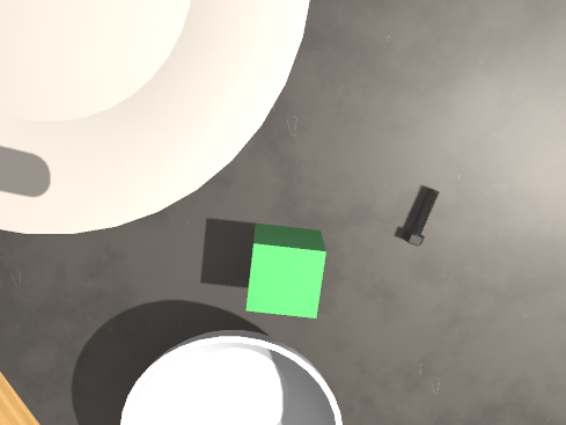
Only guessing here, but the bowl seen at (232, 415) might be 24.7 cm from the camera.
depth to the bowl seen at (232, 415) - 32.9 cm
